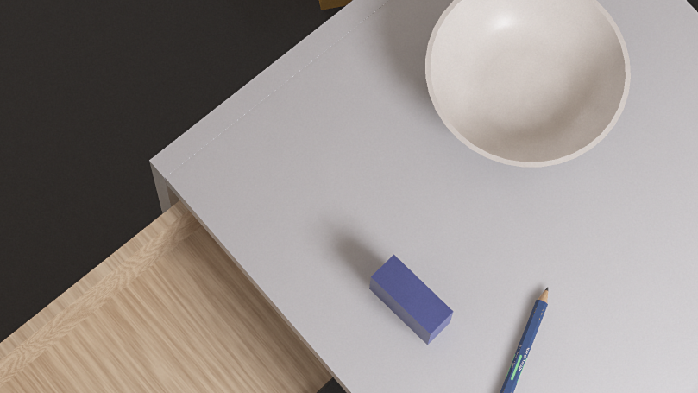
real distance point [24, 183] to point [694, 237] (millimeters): 511
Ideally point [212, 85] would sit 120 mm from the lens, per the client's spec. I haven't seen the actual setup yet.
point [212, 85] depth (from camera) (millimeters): 1441
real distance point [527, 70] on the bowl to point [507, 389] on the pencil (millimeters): 193
